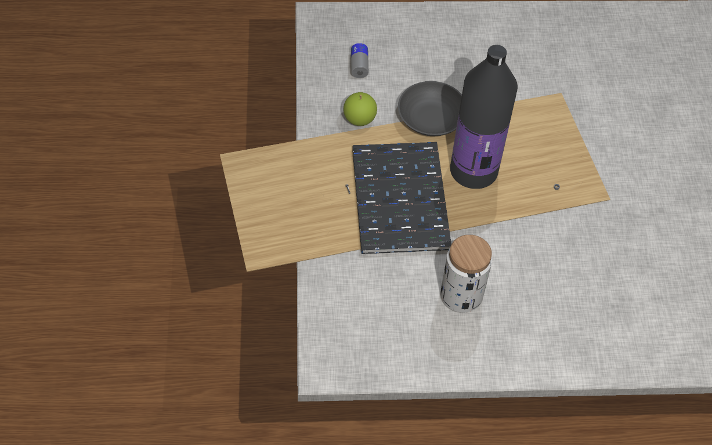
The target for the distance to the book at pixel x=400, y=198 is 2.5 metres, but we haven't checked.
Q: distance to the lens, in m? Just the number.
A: 1.93
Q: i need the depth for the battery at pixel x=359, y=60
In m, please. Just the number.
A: 2.09
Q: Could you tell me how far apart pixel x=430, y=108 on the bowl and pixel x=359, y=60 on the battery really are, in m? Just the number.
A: 0.17
